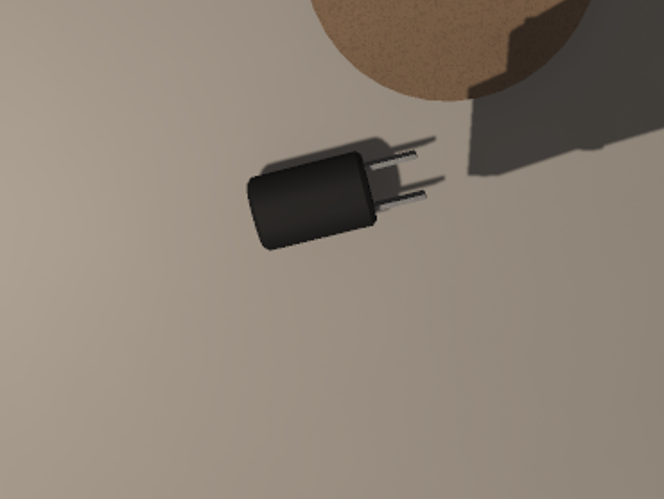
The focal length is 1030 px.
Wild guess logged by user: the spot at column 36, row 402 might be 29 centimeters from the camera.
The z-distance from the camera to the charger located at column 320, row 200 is 31 centimeters.
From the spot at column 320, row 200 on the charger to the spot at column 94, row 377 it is 10 centimeters.
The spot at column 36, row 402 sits 35 centimeters from the camera.
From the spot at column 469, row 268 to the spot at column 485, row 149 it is 4 centimeters.
